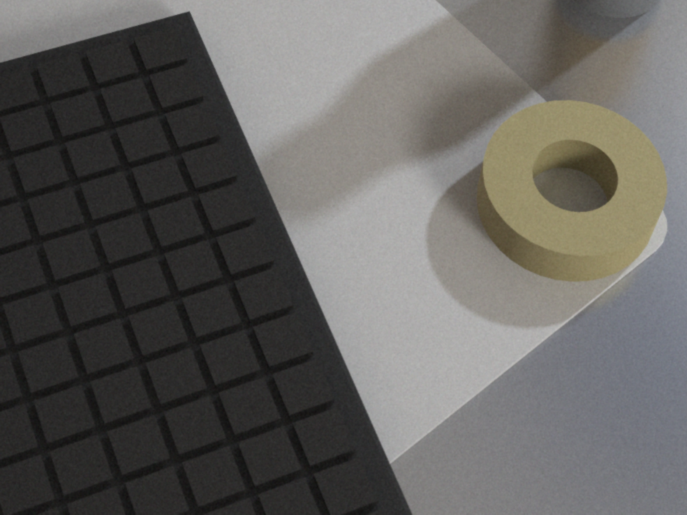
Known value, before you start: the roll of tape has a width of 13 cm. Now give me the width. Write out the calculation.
Actual size = 13.0 cm (as stated)
So the width is 13.0 cm.
